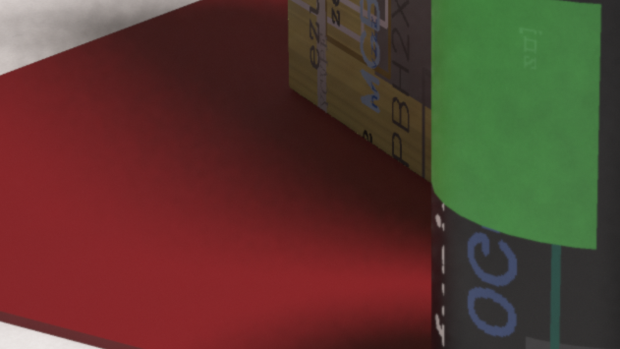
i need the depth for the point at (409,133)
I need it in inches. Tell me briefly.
The depth is 27 inches.

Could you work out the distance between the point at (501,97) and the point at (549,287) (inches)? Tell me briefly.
They're about 1.3 inches apart.

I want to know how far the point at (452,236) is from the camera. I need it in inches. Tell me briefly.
Approximately 20.6 inches.

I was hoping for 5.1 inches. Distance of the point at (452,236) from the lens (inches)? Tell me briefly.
Approximately 20.6 inches.

